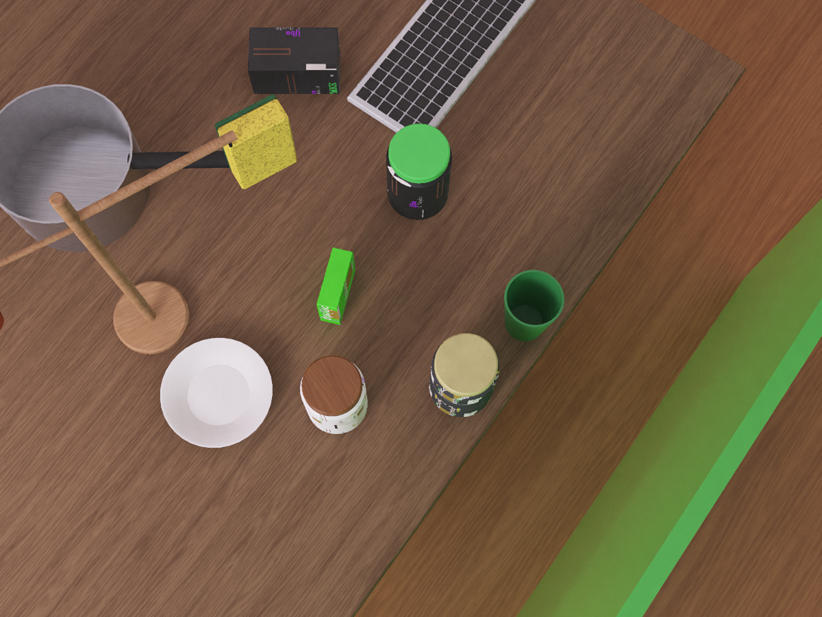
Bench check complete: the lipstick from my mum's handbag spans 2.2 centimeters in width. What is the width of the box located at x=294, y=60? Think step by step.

Depth ≈ 147.4 cm
Edges: (248, 60), (340, 60)
Size in pixels = 340 − 248 = 92 px
Focal length ≈ 1050 px
Actual size = depth × size in pixels / focal length = 147.4 × 92 / 1050 = 12.9 cm
